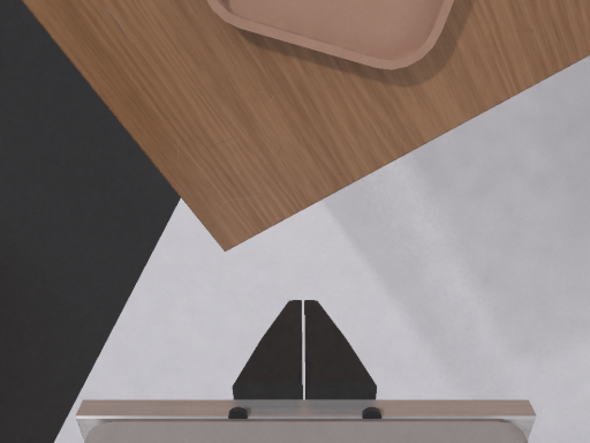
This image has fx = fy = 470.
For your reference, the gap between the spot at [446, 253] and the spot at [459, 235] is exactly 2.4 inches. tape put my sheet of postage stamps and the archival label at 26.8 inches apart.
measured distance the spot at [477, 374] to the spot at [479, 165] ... 28.7 inches
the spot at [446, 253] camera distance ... 51.2 inches
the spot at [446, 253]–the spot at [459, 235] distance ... 2.4 inches
